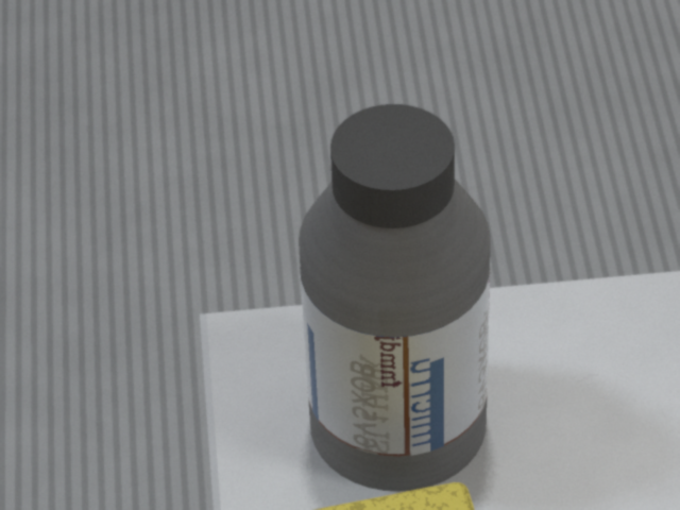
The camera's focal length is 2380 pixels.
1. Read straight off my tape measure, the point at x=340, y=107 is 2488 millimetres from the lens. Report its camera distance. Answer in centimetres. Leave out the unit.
248.8
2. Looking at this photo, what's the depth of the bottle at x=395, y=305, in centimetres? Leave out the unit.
79.6
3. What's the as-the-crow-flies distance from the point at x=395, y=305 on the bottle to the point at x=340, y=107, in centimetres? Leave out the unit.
170.1
